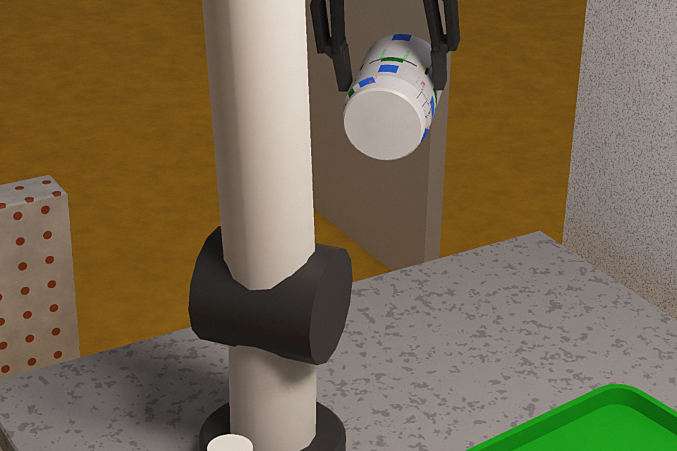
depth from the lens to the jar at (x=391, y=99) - 1.28 m
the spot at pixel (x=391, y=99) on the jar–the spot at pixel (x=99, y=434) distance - 0.4 m
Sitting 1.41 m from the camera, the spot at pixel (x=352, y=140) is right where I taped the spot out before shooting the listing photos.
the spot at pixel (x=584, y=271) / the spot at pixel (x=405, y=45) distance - 0.37 m
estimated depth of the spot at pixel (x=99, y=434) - 1.33 m
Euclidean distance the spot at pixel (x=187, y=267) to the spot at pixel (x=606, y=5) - 2.26 m
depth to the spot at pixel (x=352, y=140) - 1.41 m
